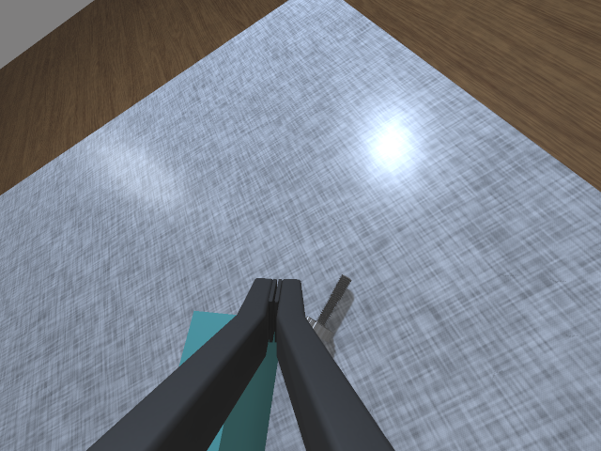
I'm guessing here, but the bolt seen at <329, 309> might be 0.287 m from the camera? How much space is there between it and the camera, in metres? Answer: Somewhere near 0.231 m.
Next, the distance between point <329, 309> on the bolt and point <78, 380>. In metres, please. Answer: That's roughly 0.281 m.
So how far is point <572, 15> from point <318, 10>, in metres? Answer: About 1.22 m, straight-line.
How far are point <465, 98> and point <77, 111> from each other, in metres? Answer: roughly 2.734 m
